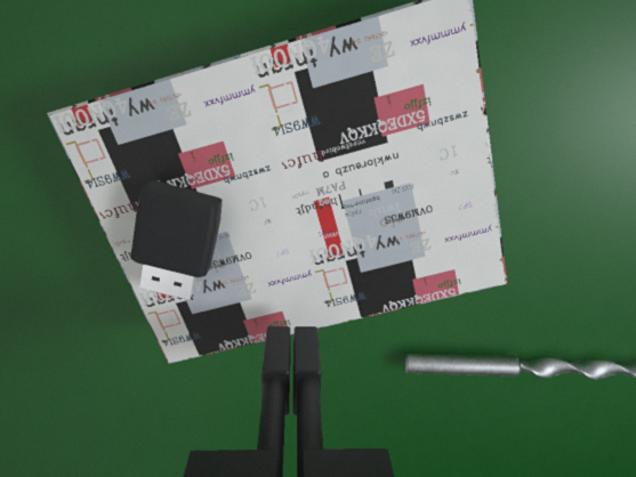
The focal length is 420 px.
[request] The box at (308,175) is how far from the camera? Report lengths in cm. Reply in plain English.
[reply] Maybe 11.5 cm.
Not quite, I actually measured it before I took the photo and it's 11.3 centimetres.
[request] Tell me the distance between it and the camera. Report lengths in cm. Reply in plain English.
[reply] The answer is 11.3 cm.
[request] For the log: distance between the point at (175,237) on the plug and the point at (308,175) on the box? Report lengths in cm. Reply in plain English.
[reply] It comes to 3.8 cm.
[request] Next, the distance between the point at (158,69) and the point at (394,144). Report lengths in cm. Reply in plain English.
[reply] I get 7.4 cm.
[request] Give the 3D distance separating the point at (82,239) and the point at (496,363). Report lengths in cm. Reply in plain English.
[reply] It comes to 15.5 cm.
